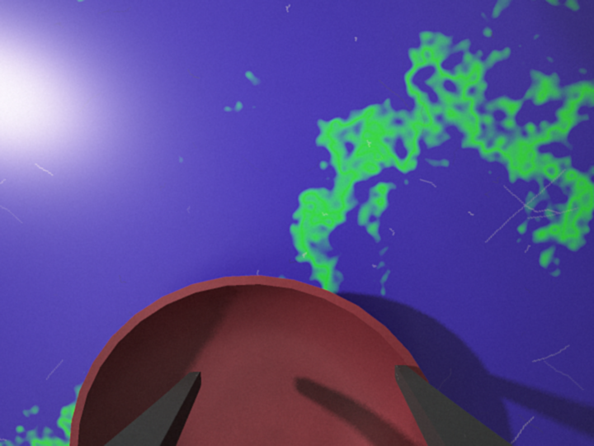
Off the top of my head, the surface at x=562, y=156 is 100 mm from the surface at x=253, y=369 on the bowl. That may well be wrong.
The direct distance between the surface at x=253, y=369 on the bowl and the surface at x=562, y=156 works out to 145 mm.
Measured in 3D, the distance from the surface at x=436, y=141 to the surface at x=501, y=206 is 36 mm.
